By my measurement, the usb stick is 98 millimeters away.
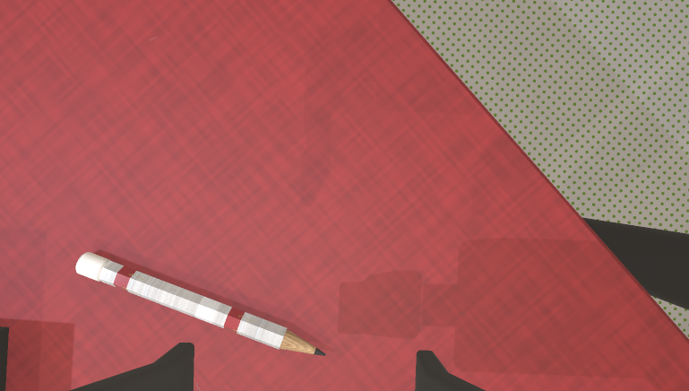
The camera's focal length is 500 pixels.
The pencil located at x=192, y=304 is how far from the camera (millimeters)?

That's 229 millimeters.

